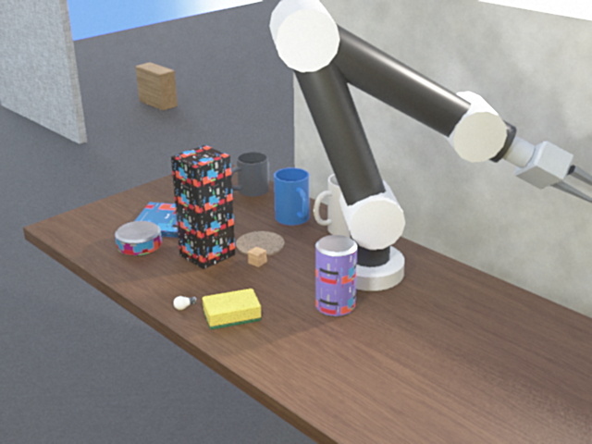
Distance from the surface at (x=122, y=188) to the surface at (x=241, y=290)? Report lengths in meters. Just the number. 2.483
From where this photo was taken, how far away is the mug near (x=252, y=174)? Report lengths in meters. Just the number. 1.701
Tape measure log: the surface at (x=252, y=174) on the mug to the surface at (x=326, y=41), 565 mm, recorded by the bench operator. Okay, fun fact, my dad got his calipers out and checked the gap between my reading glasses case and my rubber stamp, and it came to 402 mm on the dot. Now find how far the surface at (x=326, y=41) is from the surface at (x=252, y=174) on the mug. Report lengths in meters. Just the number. 0.565
